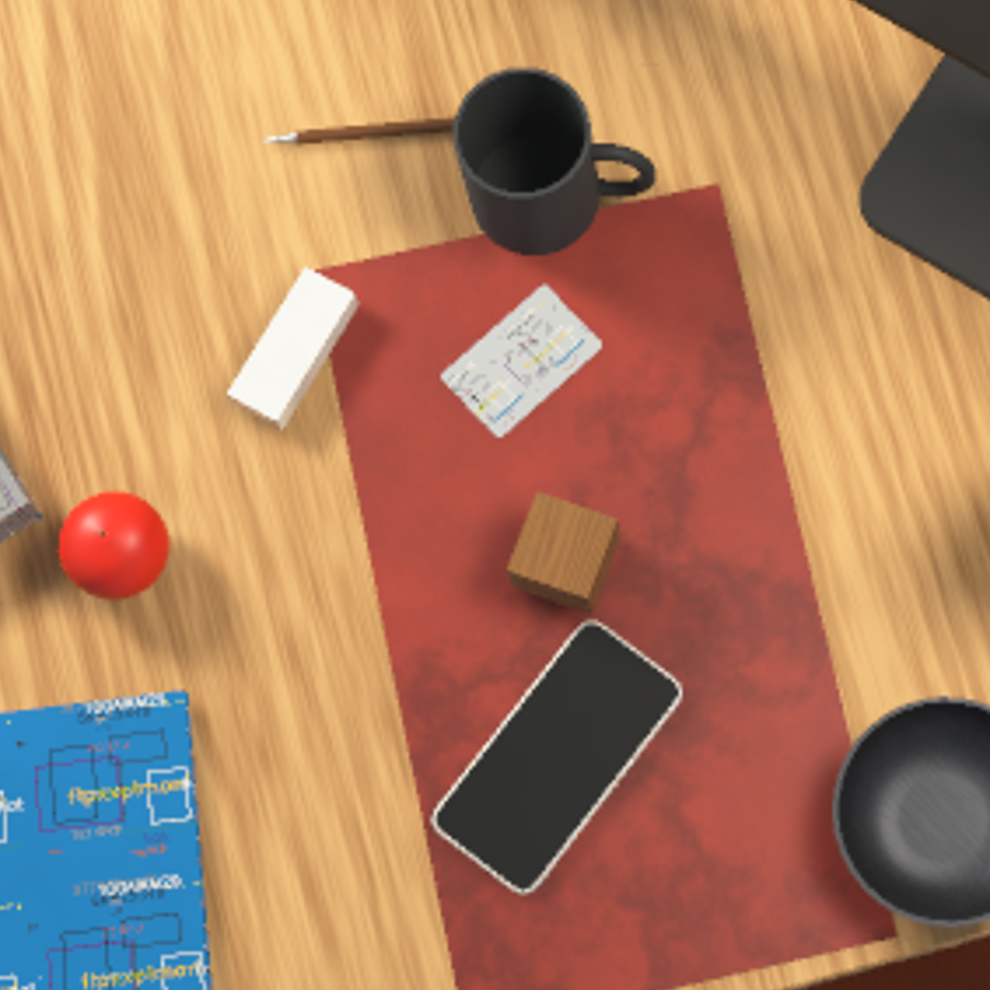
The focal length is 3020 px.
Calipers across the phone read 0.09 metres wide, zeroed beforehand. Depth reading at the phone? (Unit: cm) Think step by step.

Real span = 9.0 cm (from the question)
Opposite edges: (509, 719), (606, 794)
Apparent span = √((606 − 509)² + (794 − 719)²) = 123 px
Distance = focal length × real span ÷ apparent span = 3020 × 9.0 ÷ 123 = 221.0 cm
